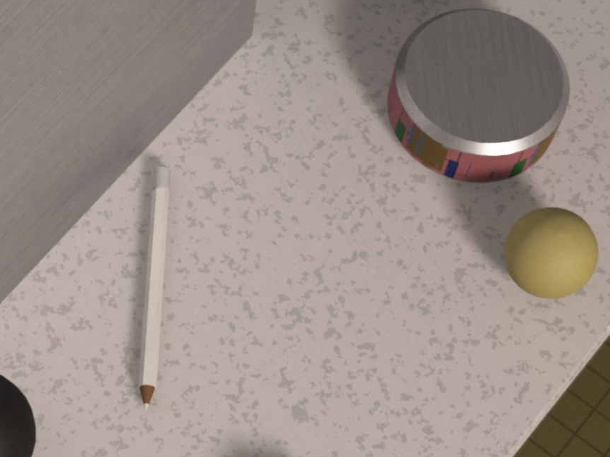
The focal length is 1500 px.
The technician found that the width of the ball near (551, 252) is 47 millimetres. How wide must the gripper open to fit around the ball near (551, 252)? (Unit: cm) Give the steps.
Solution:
Physical size = 4.7 cm (from the question)
Answer: 4.7 cm
